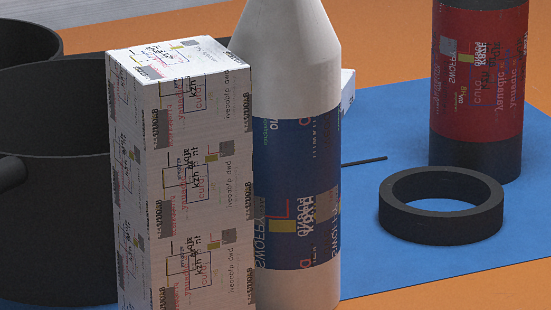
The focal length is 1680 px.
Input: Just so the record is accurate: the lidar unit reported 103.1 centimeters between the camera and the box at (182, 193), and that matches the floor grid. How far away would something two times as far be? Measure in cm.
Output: 206.2 centimeters
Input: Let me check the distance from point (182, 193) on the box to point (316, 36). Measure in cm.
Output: Approx. 13.2 centimeters
